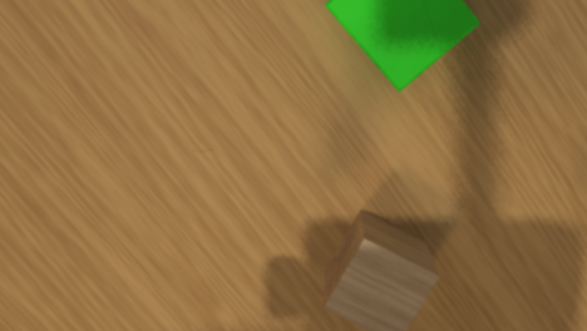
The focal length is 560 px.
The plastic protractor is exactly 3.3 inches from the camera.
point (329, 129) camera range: 9.3 inches.
